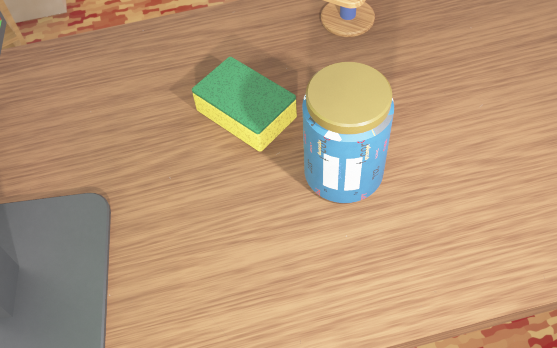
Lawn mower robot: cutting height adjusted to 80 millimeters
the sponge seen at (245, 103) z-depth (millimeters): 704
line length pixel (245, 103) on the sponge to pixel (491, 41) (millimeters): 338
